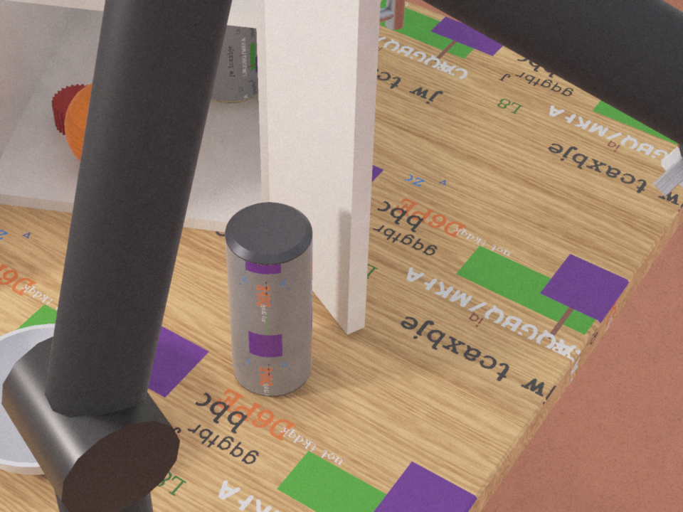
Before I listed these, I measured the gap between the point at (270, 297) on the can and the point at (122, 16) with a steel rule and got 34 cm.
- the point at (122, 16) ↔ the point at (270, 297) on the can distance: 34 cm
